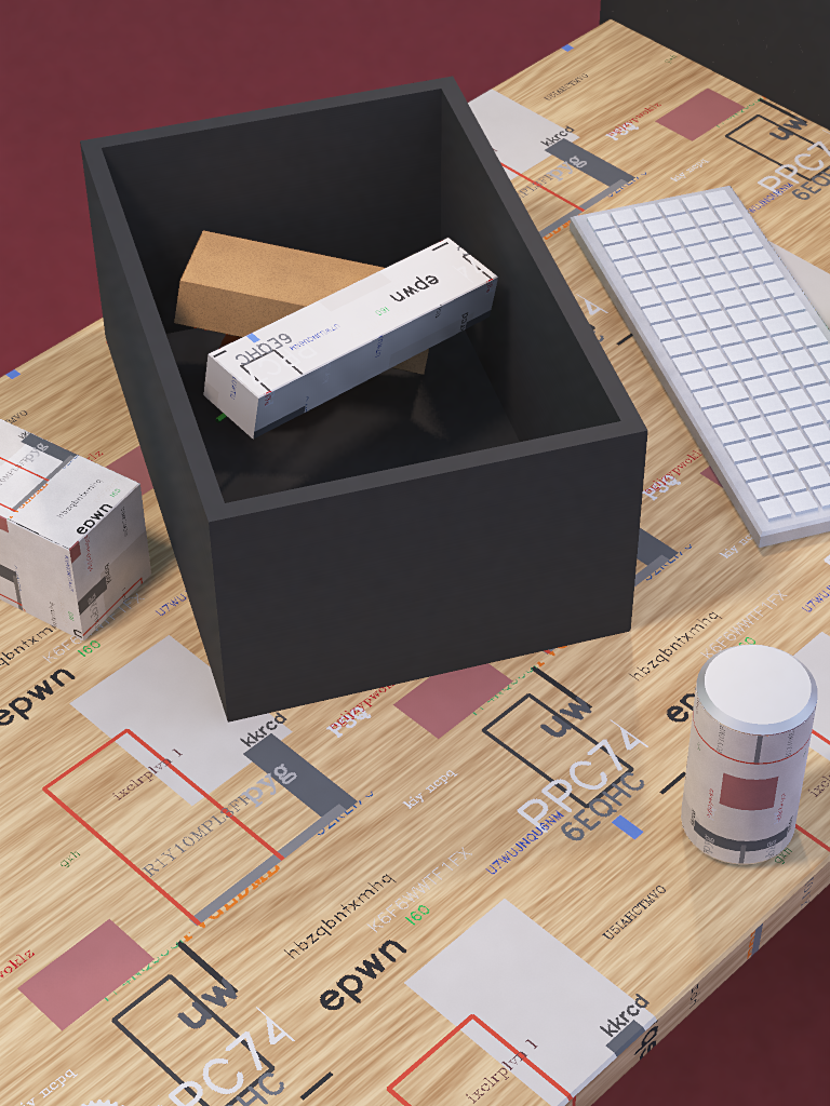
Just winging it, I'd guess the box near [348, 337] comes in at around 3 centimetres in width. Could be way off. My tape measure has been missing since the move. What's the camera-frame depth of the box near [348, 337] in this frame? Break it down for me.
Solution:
Real size ~ 5.9 cm
Opposite edges: (329, 295), (372, 377)
Apparent size = sqrt((372 - 329)**2 + (377 - 295)**2) = 93 px
Focal length ~ 2330 px
Depth = focal length * real size / apparent size = 2330 * 5.9 / 93 = 147.8 cm
